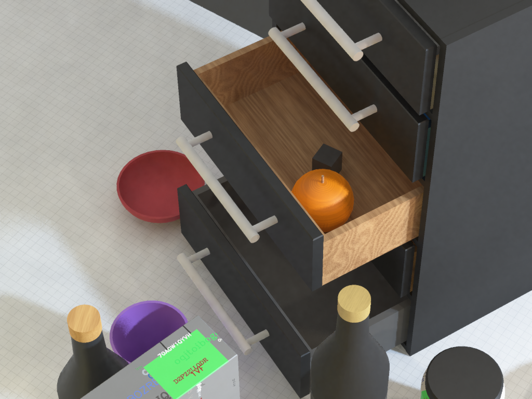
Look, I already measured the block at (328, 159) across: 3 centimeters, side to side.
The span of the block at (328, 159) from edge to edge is 3 centimeters.
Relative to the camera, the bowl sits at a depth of 184 centimeters.
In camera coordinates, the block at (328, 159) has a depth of 156 centimeters.
